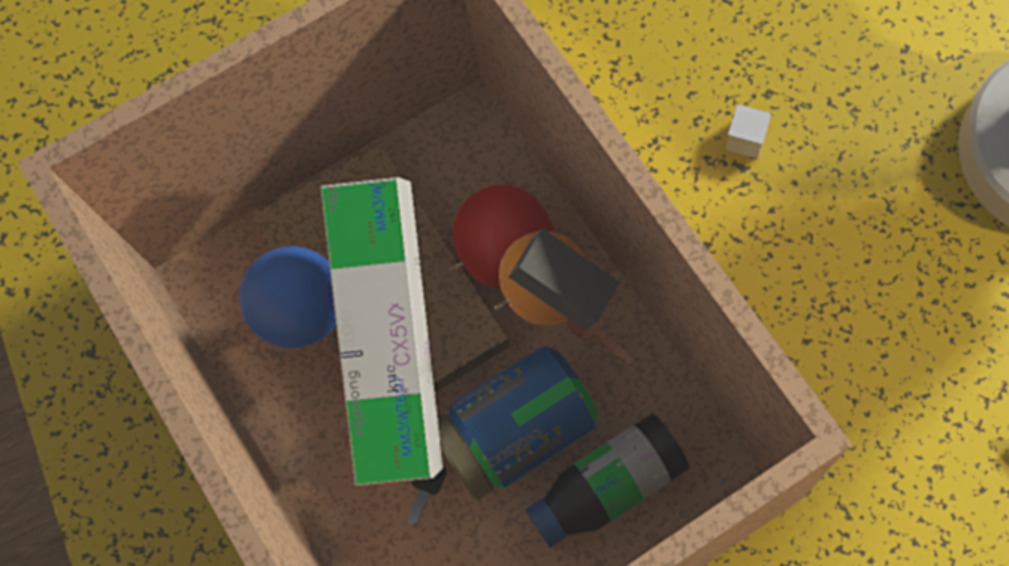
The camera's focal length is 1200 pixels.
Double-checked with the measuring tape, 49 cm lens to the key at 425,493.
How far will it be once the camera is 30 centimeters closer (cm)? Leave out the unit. 19
